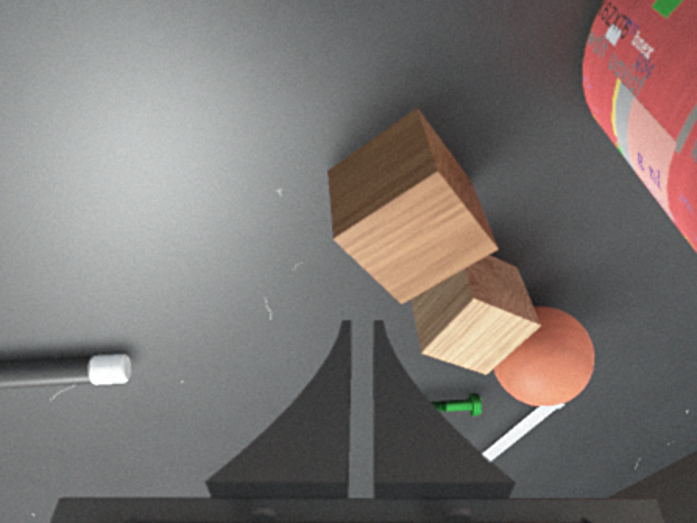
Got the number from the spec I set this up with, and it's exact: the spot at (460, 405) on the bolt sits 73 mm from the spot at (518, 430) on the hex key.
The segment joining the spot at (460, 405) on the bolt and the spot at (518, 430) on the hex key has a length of 73 mm.
